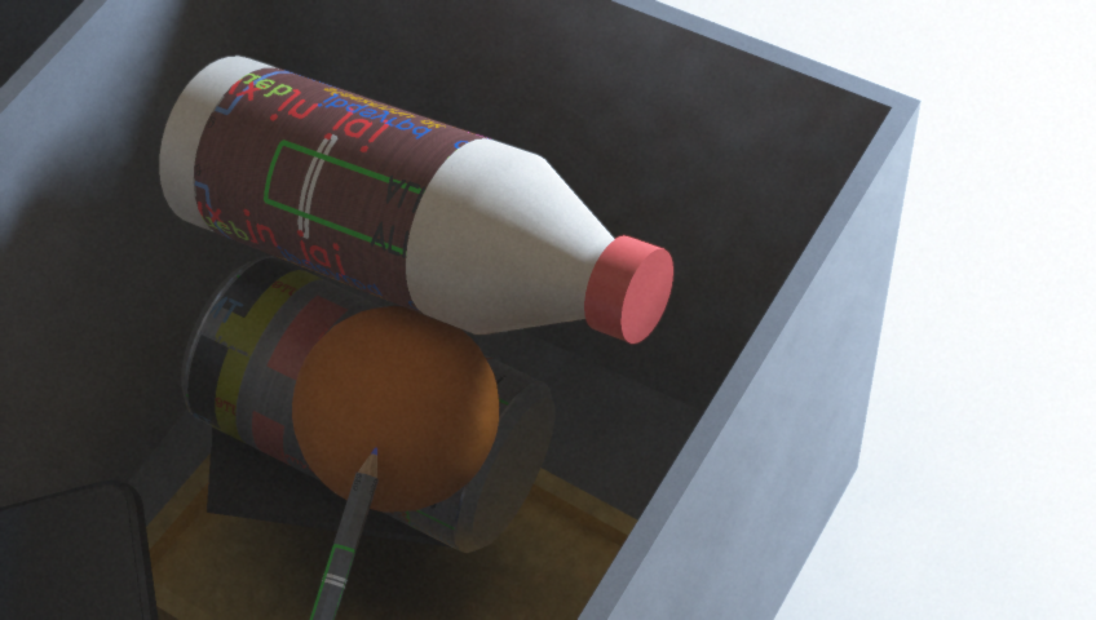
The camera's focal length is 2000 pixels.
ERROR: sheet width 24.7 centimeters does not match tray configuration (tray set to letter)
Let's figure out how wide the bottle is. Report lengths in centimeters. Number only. 5.7
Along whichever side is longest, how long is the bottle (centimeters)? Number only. 17.5
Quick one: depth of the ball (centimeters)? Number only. 61.5
